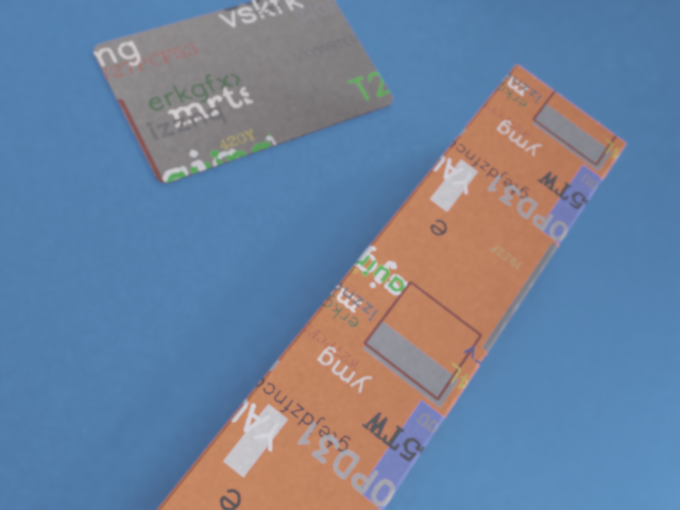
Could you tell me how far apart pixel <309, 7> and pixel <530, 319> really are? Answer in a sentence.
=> Measured in 3D, the distance from pixel <309, 7> to pixel <530, 319> is 131 mm.
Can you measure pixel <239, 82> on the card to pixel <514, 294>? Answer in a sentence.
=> The segment joining pixel <239, 82> on the card and pixel <514, 294> has a length of 119 mm.
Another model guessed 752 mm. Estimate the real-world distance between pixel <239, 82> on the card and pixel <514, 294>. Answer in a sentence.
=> The direct distance between pixel <239, 82> on the card and pixel <514, 294> works out to 119 mm.
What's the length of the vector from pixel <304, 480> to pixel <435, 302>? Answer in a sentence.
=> The segment joining pixel <304, 480> and pixel <435, 302> has a length of 56 mm.
